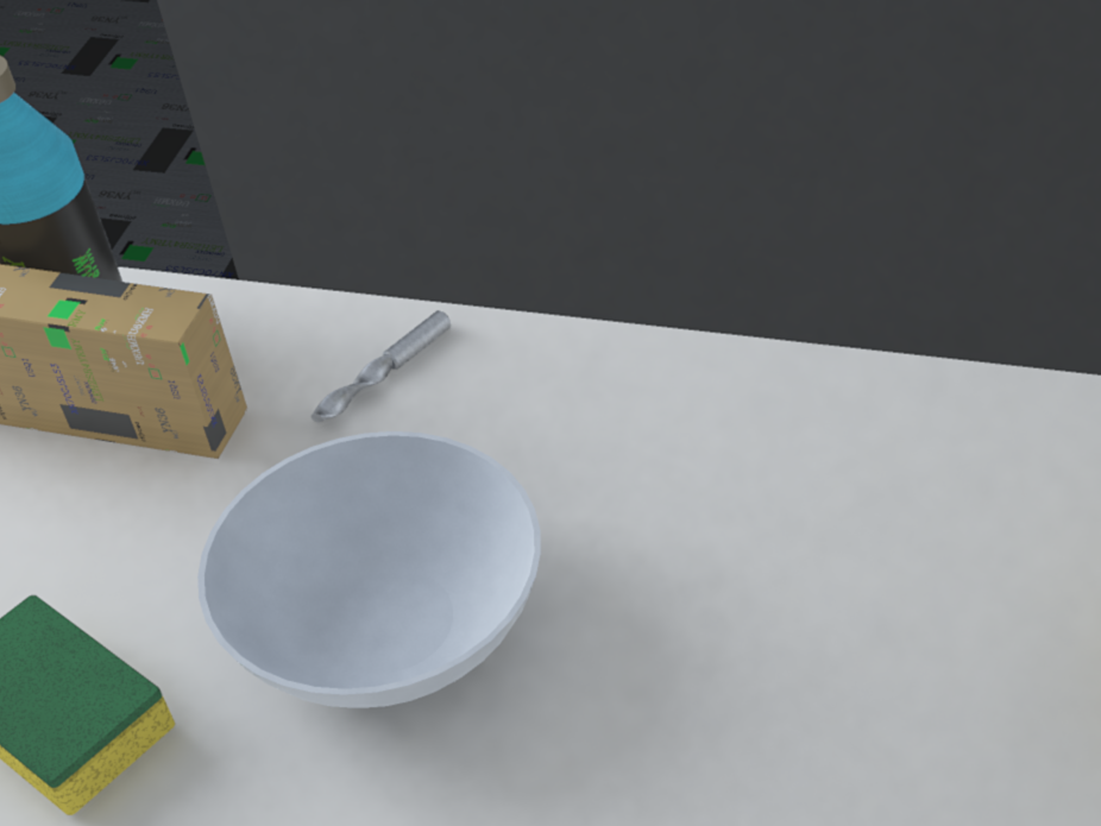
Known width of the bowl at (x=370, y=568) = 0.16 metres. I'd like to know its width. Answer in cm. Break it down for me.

Physical size ~ 16.0 cm (given)
So the width is 16.0 cm.
